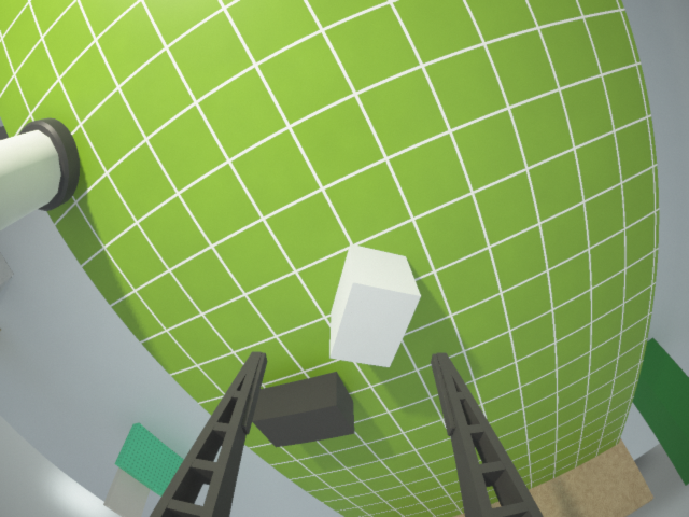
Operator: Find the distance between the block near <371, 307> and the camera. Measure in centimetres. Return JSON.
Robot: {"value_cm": 23.6}
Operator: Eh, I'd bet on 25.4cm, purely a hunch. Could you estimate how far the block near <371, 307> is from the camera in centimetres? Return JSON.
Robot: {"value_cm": 23.6}
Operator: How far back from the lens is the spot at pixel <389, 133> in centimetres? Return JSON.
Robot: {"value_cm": 24.2}
